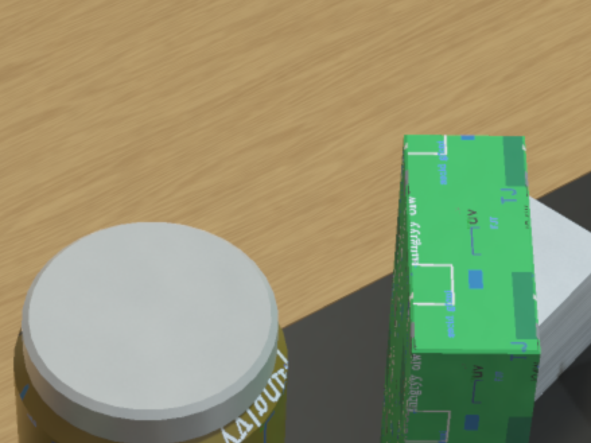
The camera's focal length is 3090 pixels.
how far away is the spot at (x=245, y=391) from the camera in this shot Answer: about 0.843 m
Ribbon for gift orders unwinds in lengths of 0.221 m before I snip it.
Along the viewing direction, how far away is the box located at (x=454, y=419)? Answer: about 0.837 m
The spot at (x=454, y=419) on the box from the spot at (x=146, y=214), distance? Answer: about 1.222 m
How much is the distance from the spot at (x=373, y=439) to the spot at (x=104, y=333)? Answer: about 0.191 m
